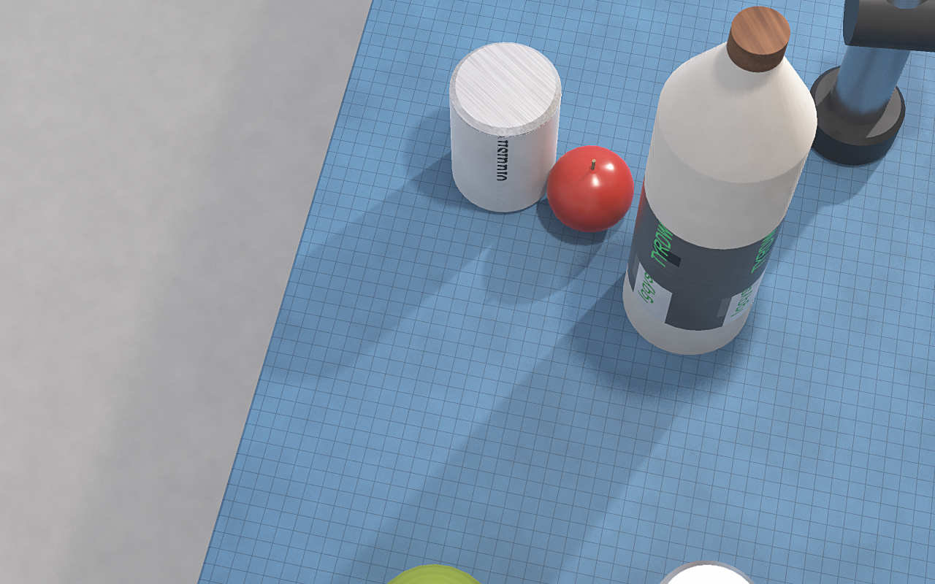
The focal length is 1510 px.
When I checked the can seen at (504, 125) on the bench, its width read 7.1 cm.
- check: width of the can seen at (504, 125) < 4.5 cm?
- no
